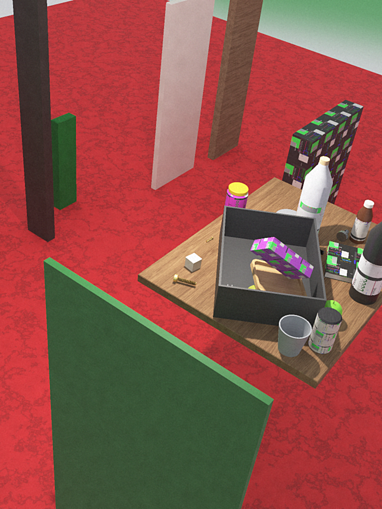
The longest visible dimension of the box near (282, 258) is 0.19 m.
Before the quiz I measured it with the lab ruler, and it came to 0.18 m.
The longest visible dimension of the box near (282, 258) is 0.18 m.
